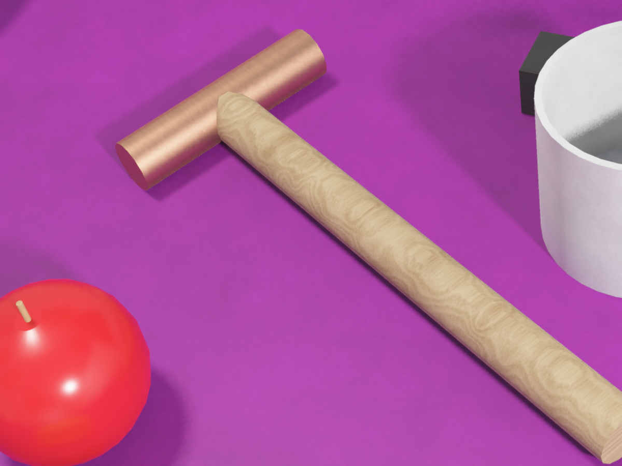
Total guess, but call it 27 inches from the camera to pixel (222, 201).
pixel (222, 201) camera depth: 24.2 inches
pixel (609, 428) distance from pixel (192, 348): 7.2 inches
